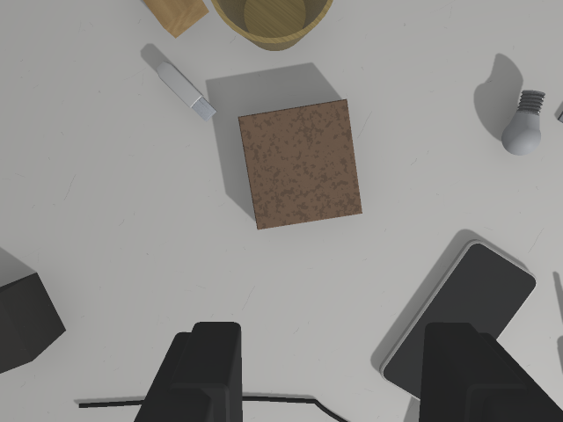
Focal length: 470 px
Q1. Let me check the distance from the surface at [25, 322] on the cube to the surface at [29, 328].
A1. ~6 millimeters

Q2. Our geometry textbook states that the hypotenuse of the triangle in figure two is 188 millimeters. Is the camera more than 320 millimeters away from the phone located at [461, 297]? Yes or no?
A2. yes

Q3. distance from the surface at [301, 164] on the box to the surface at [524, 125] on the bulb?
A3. ~169 millimeters

